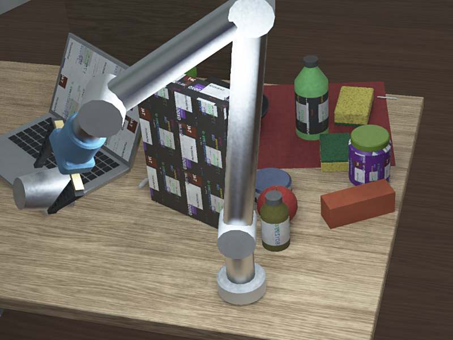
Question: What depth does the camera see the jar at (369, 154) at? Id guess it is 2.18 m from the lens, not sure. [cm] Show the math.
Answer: True size ≈ 11.1 cm
Endpoints: (370, 124), (370, 182)
Size in pixels = 182 - 124 = 58 px
Focal length ≈ 980 px
Depth = focal length × true size / size in pixels = 980 × 11.1 / 58 = 187.6 cm
